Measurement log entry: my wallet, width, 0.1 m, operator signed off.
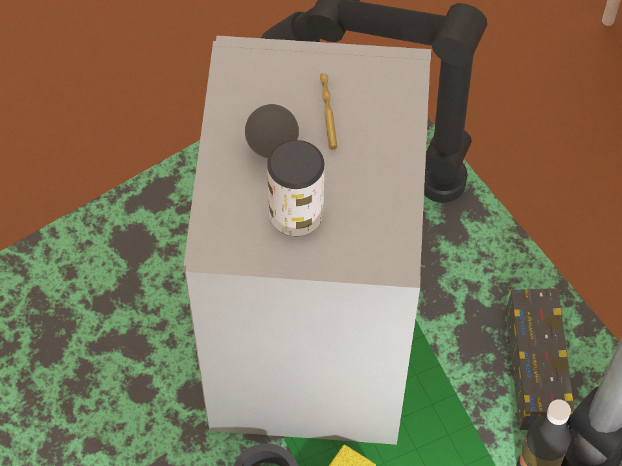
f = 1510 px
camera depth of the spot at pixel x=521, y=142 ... 3.29 m
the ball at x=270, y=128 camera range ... 1.82 m
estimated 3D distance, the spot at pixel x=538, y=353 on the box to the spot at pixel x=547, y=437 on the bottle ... 0.2 m
